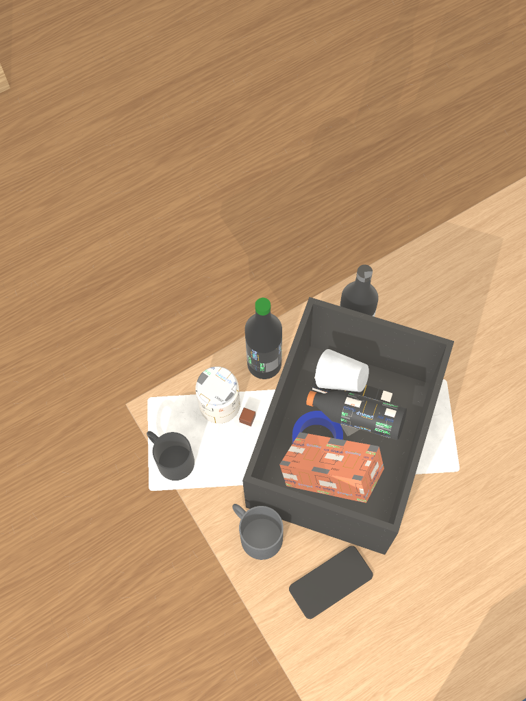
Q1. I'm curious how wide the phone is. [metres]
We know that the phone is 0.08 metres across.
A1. 0.08

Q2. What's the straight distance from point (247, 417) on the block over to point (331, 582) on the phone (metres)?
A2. 0.4

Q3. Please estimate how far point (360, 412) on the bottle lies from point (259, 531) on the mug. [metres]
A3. 0.34

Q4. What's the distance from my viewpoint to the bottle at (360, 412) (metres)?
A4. 1.91

